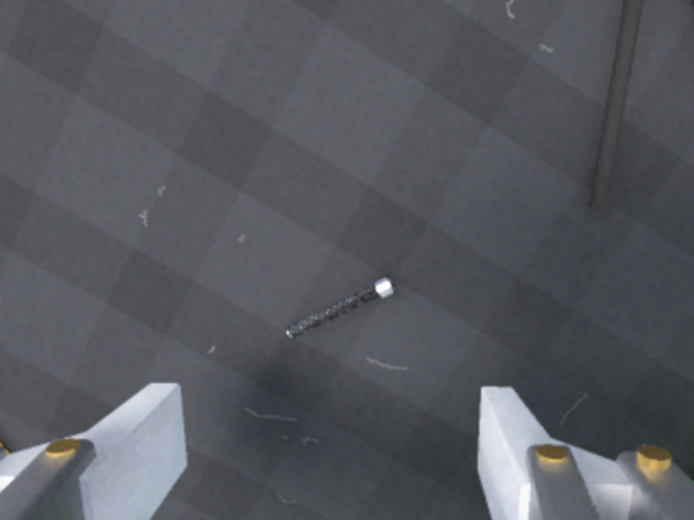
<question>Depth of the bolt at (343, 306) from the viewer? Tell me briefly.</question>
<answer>About 0.154 m.</answer>
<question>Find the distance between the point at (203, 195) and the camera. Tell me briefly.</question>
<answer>I'd say 0.156 m.</answer>
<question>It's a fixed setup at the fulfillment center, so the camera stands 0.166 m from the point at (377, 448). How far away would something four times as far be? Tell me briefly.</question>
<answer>That would be 0.664 m.</answer>
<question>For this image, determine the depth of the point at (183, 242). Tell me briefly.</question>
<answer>0.159 m.</answer>
